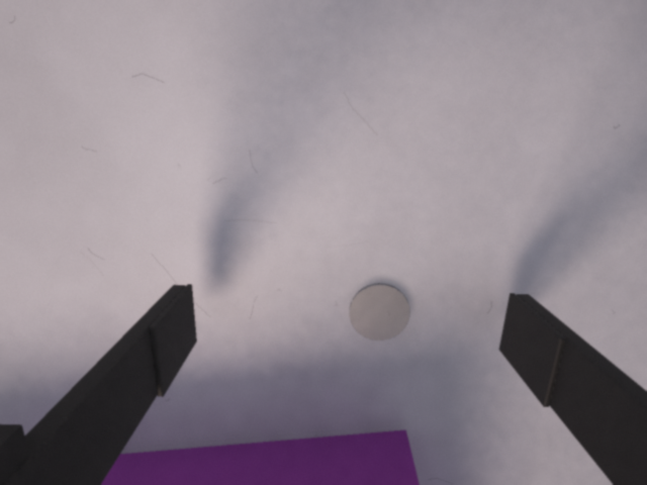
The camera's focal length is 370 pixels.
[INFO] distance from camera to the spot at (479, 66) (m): 0.12
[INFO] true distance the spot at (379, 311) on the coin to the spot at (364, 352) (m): 0.02
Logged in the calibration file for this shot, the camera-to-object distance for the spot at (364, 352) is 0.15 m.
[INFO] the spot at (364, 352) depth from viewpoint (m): 0.15
